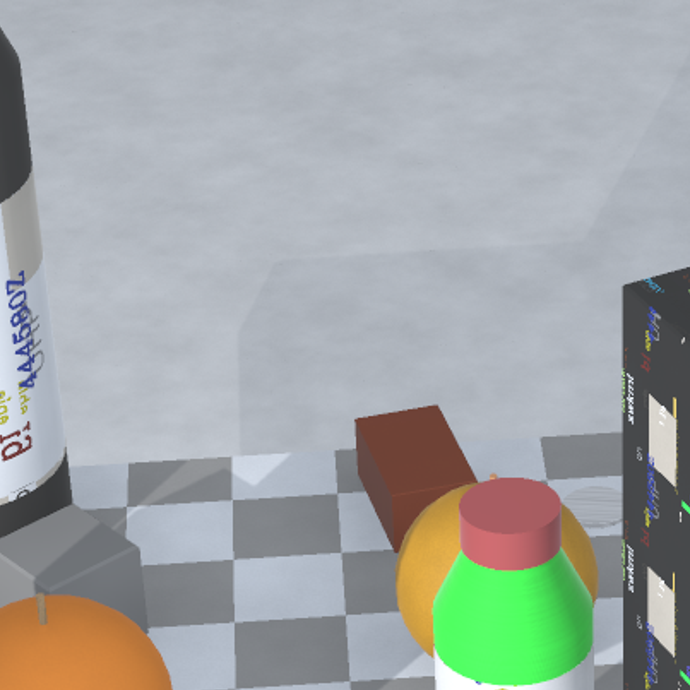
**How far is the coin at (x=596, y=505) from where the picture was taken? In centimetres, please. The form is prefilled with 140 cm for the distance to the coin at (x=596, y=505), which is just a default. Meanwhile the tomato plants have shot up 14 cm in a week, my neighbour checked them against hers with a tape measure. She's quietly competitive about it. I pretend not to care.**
approximately 113.2 cm

